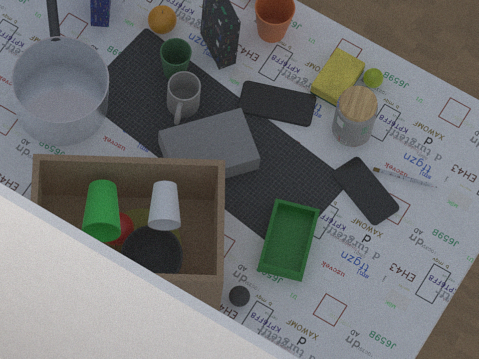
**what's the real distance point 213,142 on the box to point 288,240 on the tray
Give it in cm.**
Approx. 25cm.

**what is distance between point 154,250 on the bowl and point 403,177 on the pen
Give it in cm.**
Approx. 55cm.

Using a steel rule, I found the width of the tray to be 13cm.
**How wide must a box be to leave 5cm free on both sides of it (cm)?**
23cm.

